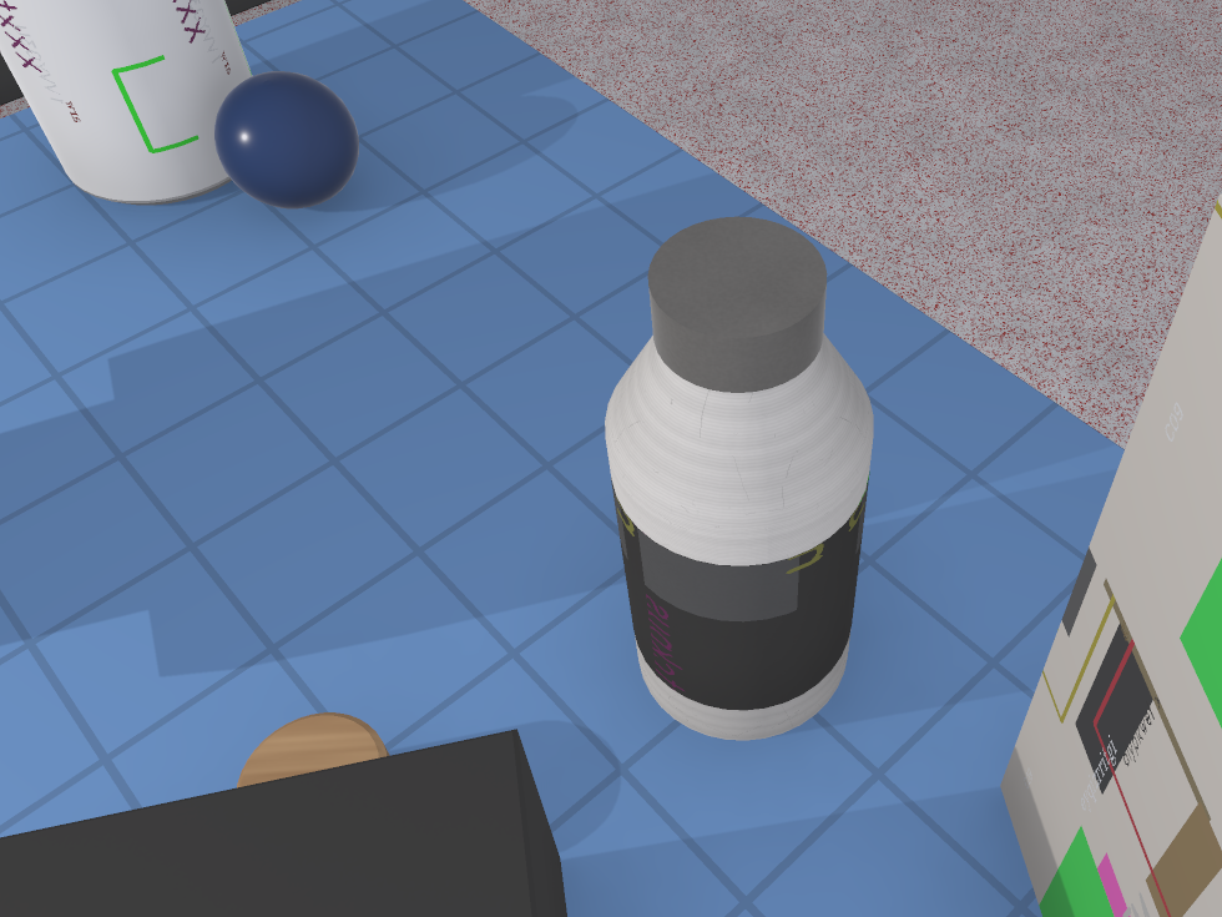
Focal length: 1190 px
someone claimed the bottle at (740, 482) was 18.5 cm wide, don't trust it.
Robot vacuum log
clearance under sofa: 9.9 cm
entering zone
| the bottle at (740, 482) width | 4.8 cm |
